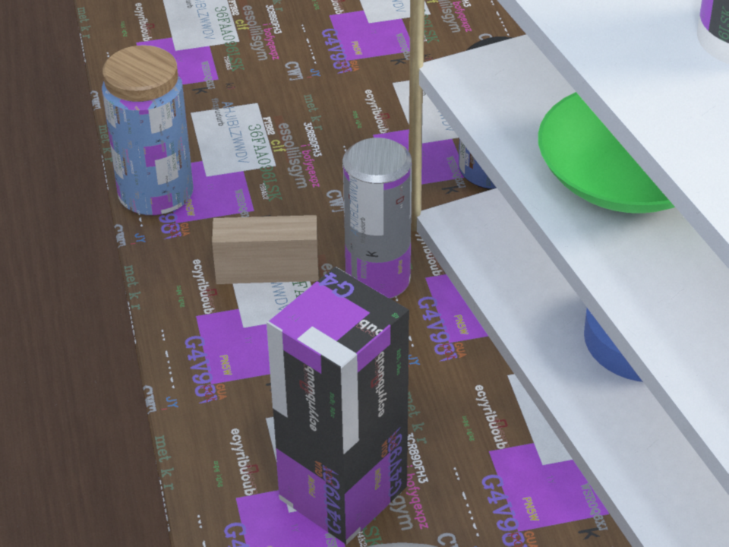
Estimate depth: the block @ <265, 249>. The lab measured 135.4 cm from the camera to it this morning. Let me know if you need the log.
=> 135.4 cm
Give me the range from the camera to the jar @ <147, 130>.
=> Around 136.9 cm
